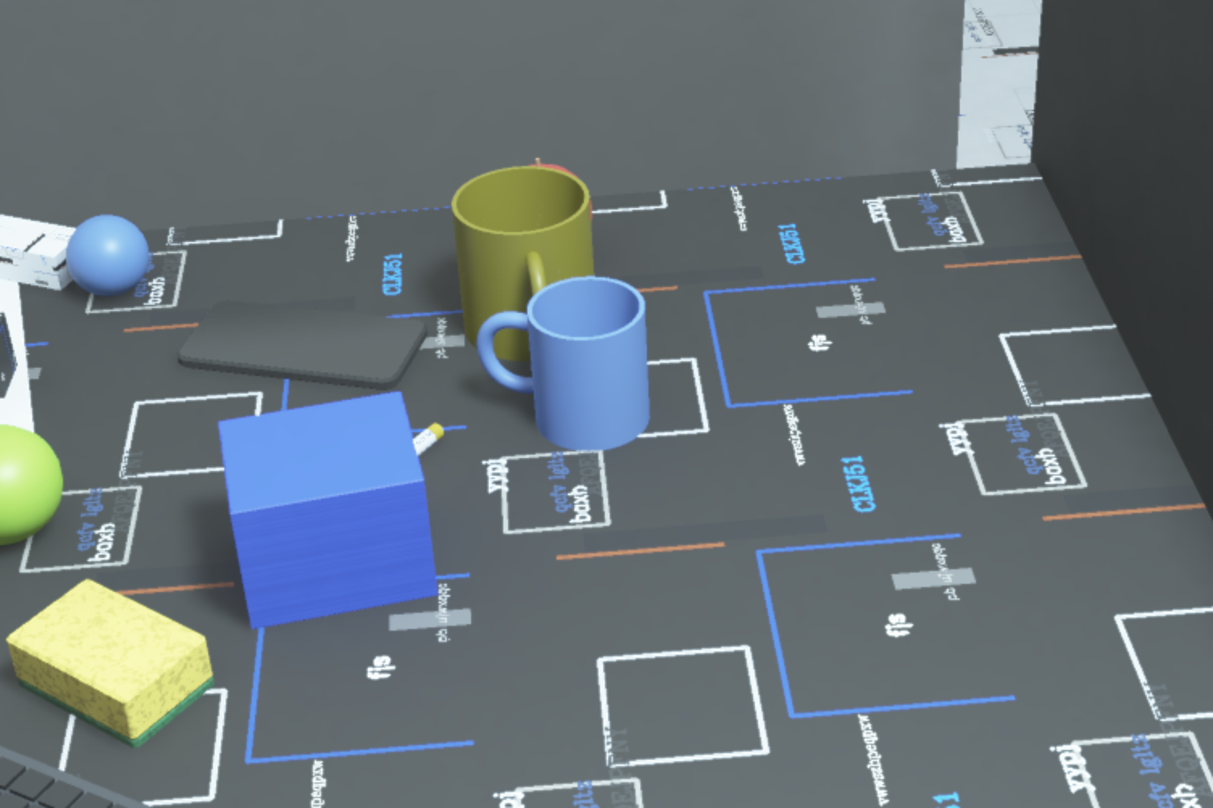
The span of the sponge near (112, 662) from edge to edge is 6.8 cm.
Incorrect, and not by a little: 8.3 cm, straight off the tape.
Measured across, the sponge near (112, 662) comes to 8.3 cm.
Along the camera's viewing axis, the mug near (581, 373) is 155.8 cm out.
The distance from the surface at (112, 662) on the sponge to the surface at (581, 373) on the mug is 40.5 cm.
